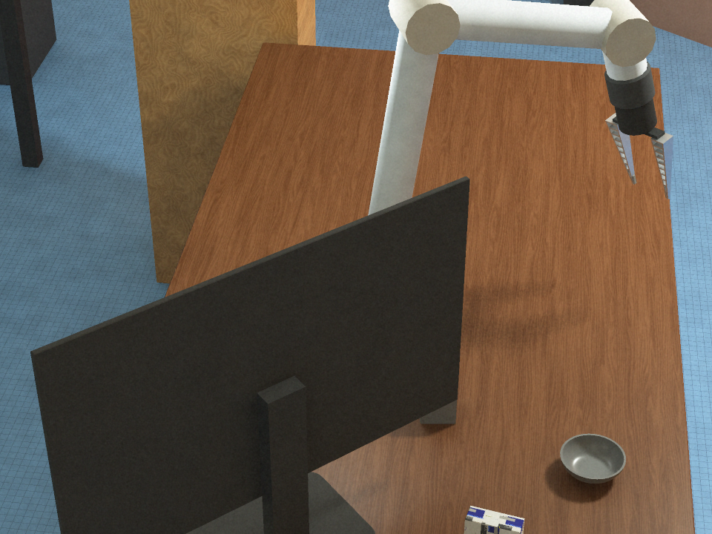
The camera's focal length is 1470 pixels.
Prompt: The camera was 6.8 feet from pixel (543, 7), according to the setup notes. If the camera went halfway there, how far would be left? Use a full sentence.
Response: That comes to 3.4 feet.

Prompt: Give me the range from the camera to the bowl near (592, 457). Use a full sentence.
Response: The bowl near (592, 457) is at a depth of 6.8 feet.

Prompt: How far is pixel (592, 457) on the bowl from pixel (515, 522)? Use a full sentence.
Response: In the real scene, pixel (592, 457) on the bowl and pixel (515, 522) are separated by 0.8 feet, point to point.

